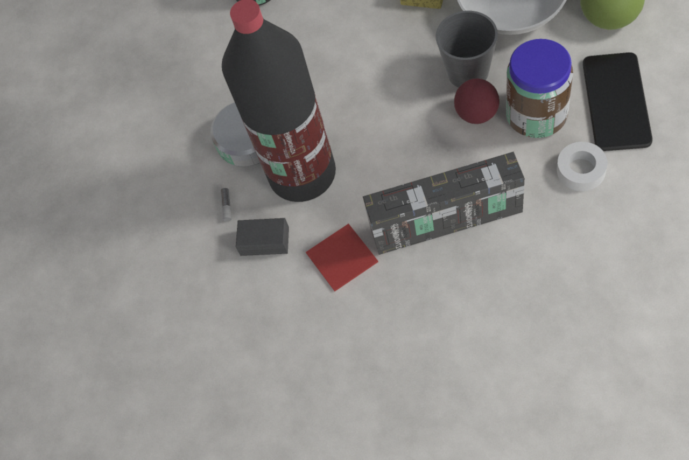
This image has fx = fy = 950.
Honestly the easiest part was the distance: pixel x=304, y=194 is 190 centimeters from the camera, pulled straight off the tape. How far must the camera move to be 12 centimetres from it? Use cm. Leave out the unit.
178
